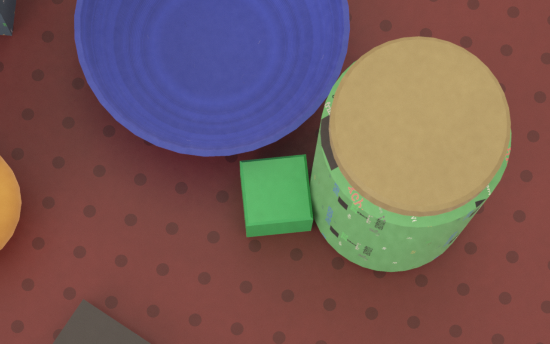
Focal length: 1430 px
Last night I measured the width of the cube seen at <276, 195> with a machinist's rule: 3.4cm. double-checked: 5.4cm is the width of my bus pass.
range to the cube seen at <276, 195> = 72.6cm.
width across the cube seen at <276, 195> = 3.4cm.
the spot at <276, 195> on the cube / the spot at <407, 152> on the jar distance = 13cm.
